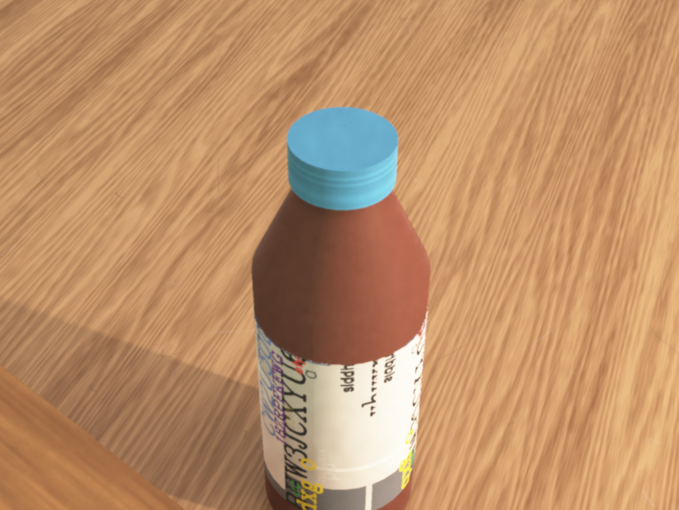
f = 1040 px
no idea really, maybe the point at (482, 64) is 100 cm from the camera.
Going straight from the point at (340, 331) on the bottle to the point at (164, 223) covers 21.7 cm.
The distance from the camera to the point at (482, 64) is 59.8 cm.
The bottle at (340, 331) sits 29.1 cm from the camera.
